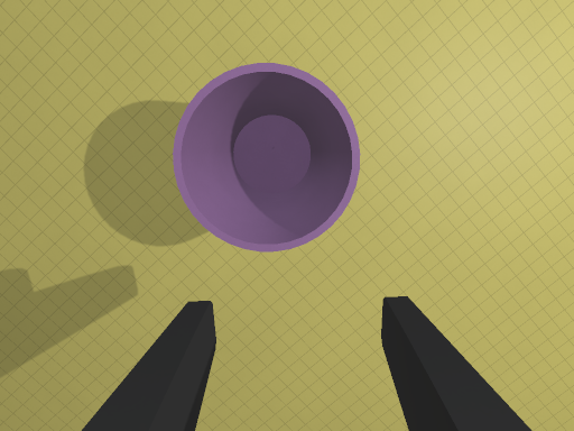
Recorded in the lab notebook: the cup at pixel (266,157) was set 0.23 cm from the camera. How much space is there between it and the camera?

That 0.23 cm doesn't fit this picture. I'd estimate 21.5 cm.

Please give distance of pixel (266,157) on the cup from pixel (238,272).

7.1 cm

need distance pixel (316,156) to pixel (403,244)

7.8 cm

